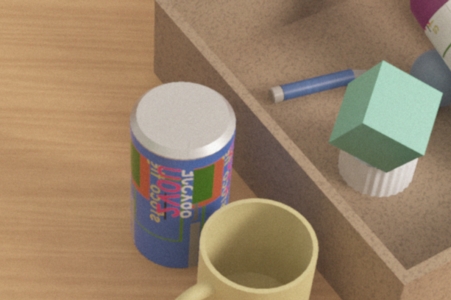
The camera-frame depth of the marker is 867 millimeters.
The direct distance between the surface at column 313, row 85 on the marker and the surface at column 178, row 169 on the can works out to 224 millimeters.
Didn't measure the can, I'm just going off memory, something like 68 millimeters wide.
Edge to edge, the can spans 64 millimeters.
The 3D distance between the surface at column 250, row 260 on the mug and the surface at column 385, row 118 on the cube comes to 132 millimeters.
